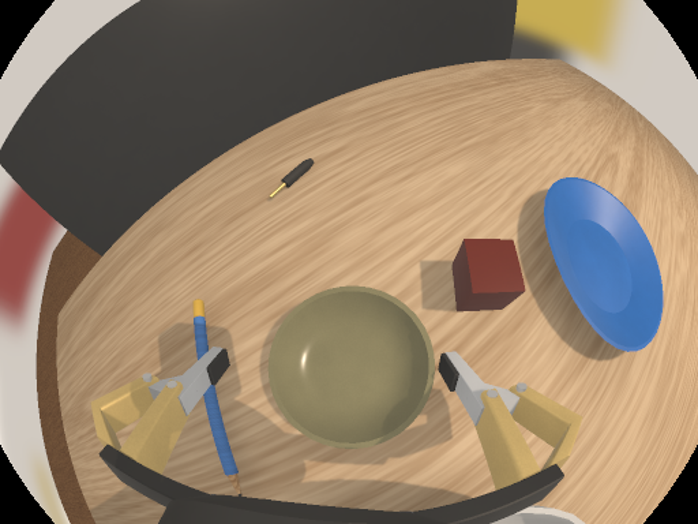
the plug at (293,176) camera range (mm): 198
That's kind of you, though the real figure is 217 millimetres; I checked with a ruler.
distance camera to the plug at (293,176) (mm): 217
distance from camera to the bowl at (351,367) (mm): 137
